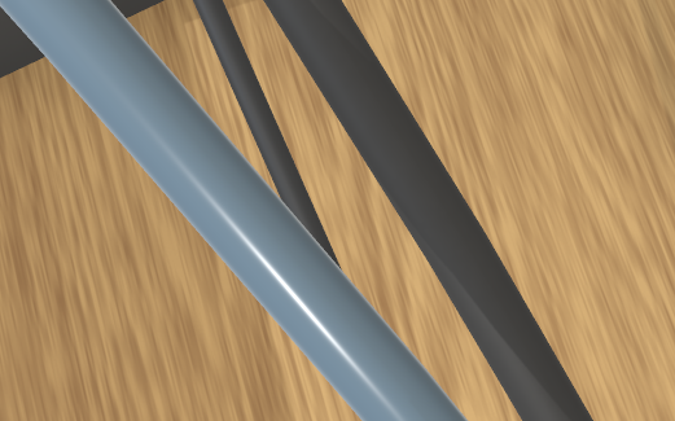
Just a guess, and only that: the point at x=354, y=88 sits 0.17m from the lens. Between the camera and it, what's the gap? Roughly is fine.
About 0.13m.
